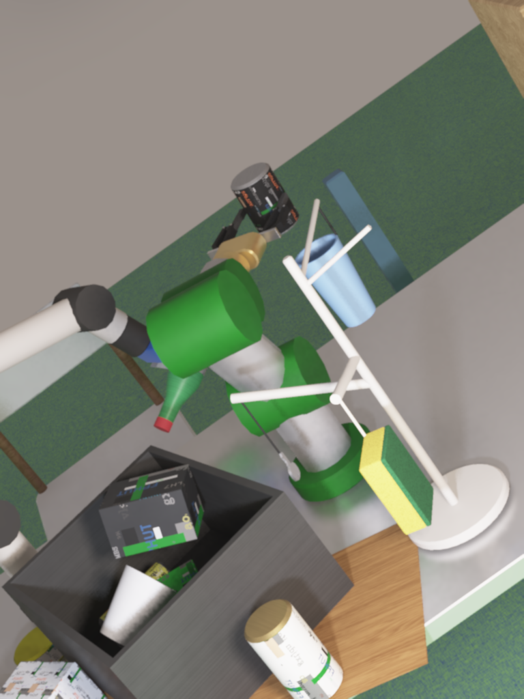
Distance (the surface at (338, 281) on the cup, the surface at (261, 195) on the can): 0.49 m
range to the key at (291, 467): 1.72 m
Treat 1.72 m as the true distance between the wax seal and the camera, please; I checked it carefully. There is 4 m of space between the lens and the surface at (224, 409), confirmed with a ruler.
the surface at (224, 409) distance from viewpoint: 4 m
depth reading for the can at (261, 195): 1.98 m
